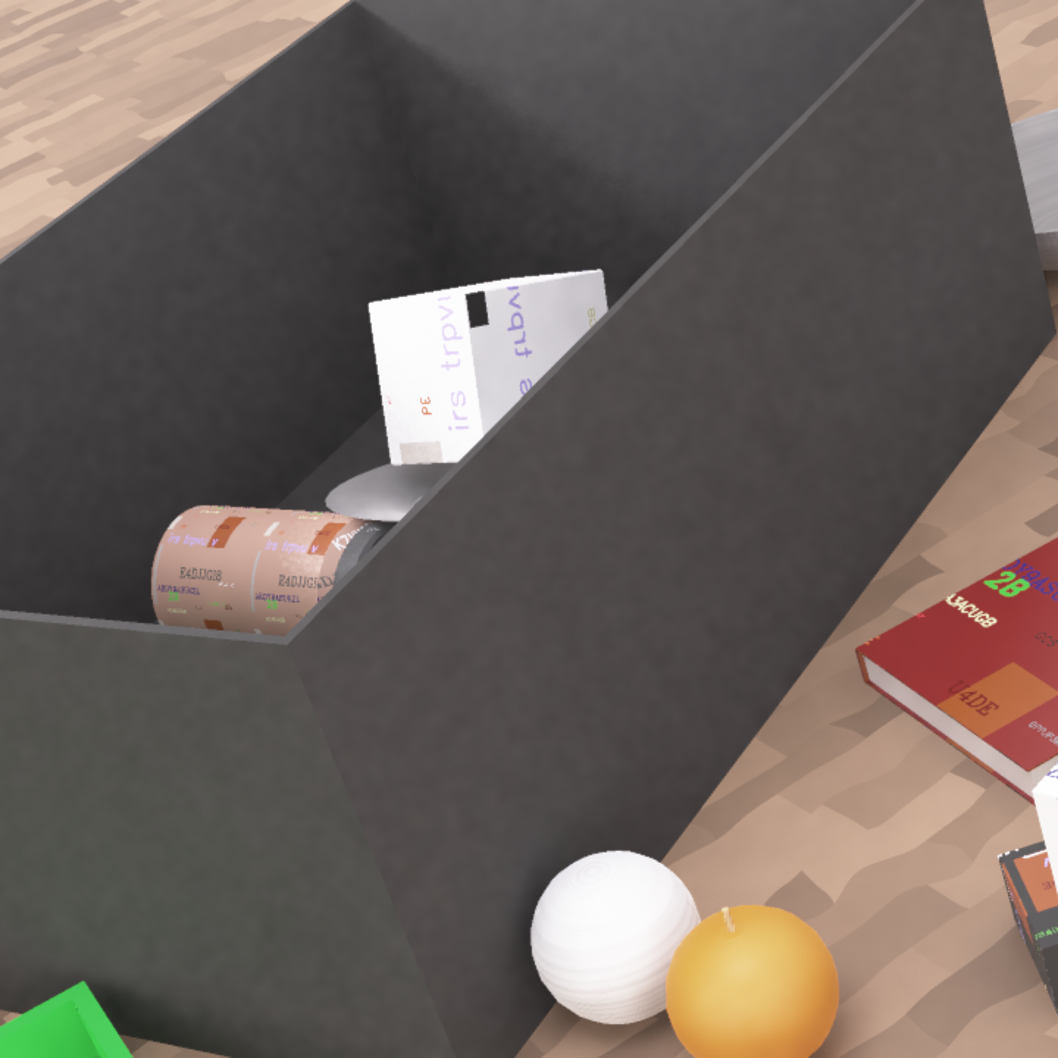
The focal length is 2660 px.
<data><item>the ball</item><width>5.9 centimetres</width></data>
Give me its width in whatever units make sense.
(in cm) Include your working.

True size ~ 5.9 cm (your figure)
So the width is 5.9 cm.
